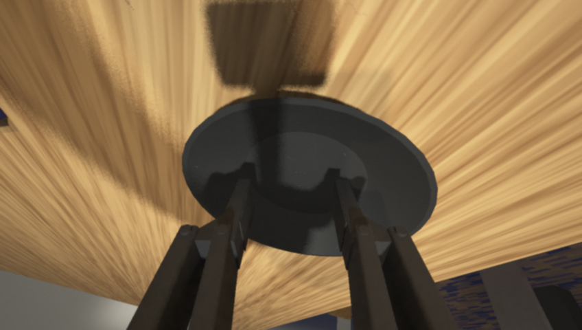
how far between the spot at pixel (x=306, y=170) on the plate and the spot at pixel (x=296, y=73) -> 6.1 cm
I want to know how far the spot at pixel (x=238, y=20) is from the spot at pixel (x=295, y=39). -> 2.5 cm
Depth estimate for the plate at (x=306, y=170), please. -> 14.5 cm
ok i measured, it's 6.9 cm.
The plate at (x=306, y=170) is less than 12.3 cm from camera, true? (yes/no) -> Yes
